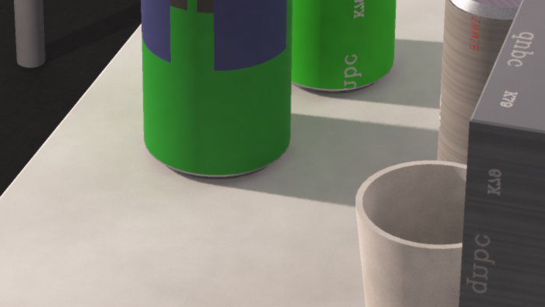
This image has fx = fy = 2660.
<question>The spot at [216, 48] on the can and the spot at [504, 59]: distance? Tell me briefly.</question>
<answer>Somewhere around 29.6 cm.</answer>
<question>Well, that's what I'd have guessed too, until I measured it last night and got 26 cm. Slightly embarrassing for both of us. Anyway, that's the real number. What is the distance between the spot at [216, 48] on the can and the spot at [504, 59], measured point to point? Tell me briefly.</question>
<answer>Straight line: 26 cm.</answer>
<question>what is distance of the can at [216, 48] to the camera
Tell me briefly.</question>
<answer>112.1 cm from the camera.</answer>
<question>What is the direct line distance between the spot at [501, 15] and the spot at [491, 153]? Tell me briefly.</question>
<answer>Straight line: 20.5 cm.</answer>
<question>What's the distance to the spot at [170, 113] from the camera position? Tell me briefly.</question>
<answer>Depth: 114.6 cm.</answer>
